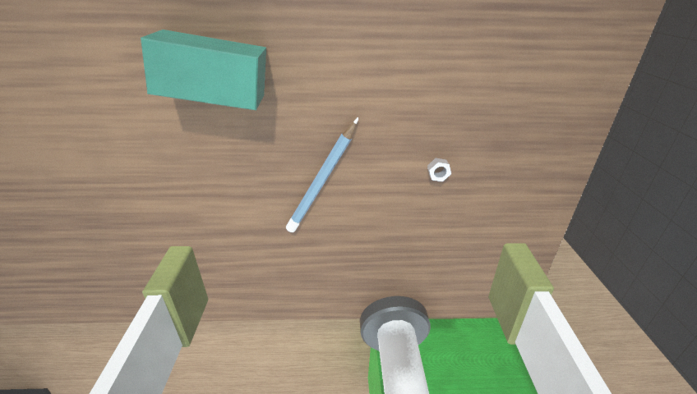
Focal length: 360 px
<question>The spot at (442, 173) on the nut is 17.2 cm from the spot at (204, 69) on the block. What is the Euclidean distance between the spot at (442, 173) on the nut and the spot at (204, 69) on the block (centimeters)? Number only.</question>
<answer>17.2</answer>
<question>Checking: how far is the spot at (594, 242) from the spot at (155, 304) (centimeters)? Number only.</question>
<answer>48.8</answer>
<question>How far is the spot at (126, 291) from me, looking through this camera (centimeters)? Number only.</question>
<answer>32.4</answer>
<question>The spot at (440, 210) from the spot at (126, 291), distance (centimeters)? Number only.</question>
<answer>28.4</answer>
